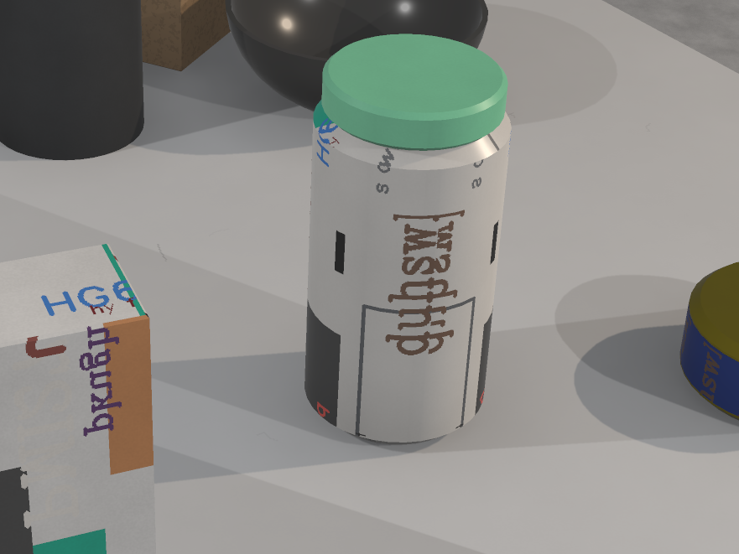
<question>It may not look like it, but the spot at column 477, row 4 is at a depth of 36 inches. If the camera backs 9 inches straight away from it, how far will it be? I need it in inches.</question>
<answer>45 inches</answer>
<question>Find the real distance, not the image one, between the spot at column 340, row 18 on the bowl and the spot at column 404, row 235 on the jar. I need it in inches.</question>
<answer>about 14 inches</answer>
